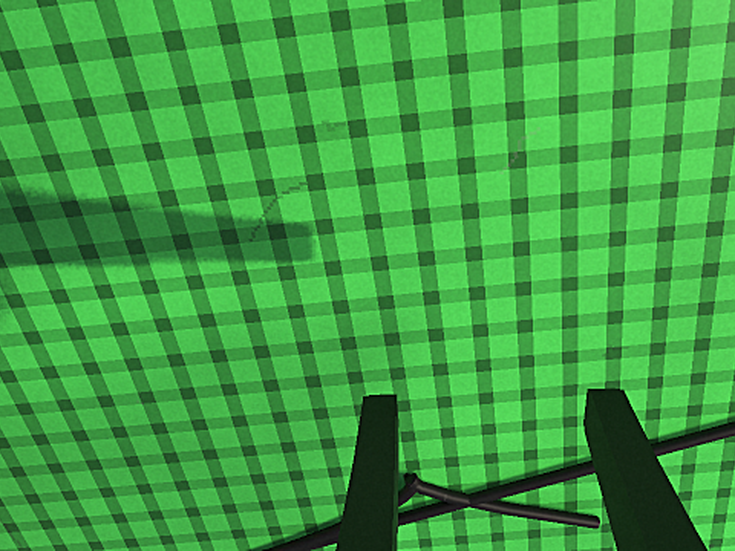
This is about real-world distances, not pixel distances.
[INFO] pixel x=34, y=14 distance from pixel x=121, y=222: 41 millimeters
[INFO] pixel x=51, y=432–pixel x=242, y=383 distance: 50 millimeters
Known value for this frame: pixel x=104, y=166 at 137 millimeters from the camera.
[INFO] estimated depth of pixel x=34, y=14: 123 millimeters
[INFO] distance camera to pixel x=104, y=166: 137 millimeters
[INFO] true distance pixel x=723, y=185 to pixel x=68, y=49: 119 millimeters
